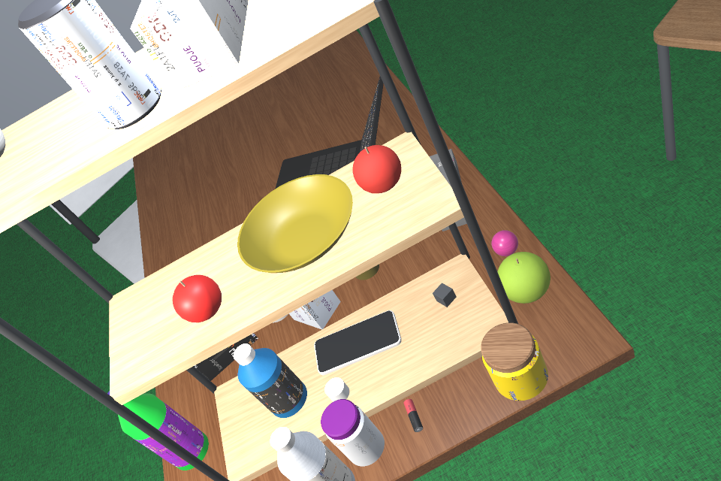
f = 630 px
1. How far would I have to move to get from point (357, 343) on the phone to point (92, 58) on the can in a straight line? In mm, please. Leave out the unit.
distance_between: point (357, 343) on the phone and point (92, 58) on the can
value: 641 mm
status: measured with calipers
641
